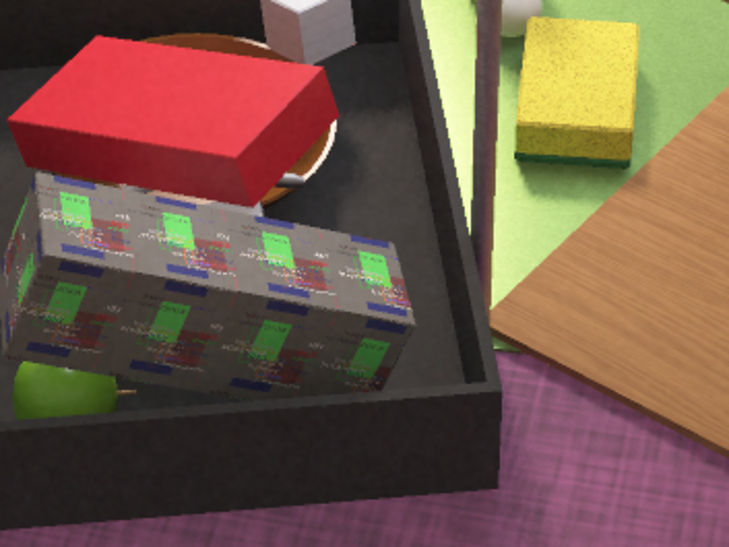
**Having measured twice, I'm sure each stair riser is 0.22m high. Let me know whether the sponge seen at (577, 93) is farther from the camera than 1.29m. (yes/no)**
Yes.

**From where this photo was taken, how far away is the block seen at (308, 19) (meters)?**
1.54m.

